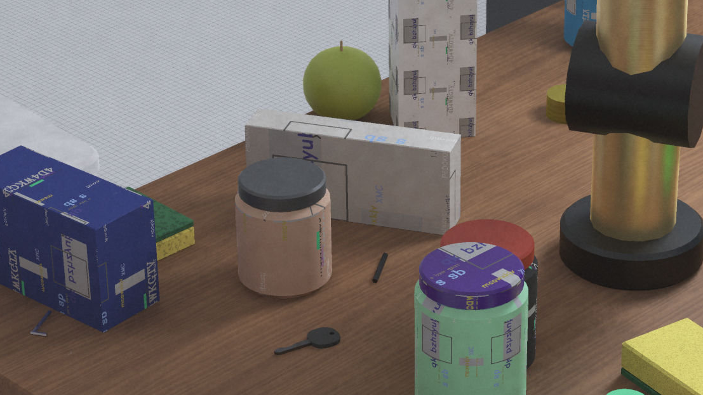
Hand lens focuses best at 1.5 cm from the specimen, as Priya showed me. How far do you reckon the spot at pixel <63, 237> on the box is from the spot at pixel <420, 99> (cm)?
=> 43 cm.
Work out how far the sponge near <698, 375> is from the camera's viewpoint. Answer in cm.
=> 166 cm.
